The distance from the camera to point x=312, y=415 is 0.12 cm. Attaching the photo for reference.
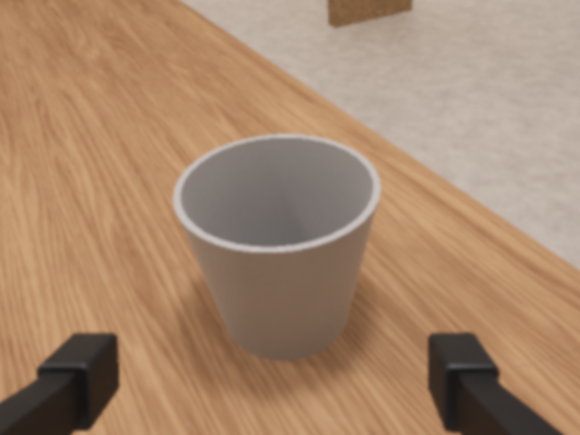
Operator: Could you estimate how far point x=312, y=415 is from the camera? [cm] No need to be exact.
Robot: 0.12 cm can't be right. It looks like about 25 cm.
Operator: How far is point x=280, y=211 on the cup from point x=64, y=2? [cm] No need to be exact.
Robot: Around 63 cm
